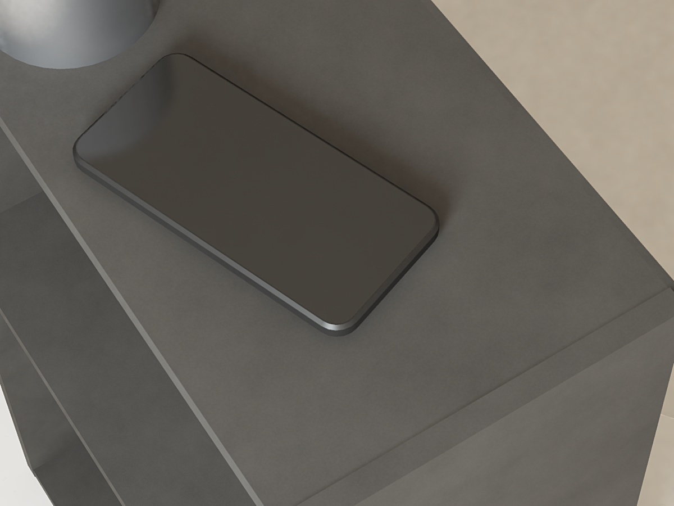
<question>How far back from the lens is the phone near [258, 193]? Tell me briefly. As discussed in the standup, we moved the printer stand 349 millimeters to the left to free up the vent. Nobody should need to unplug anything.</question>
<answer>794 millimeters or so.</answer>
